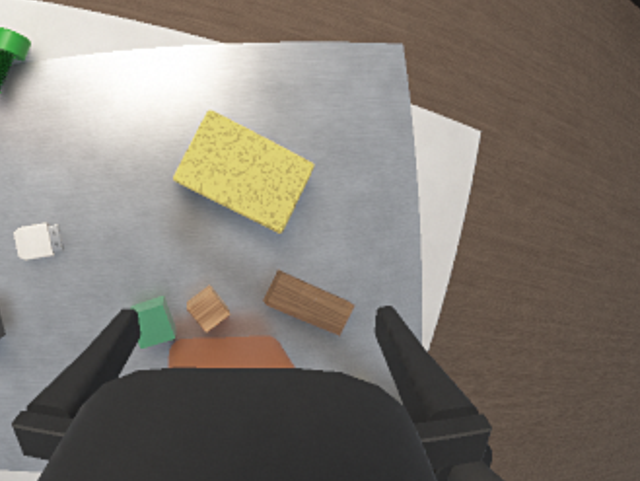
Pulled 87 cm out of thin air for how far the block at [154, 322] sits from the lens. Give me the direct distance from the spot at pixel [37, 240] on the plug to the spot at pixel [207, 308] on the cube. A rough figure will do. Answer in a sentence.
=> A straight line from the spot at pixel [37, 240] on the plug to the spot at pixel [207, 308] on the cube would be 16 cm long.
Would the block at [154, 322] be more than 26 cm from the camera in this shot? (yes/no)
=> yes
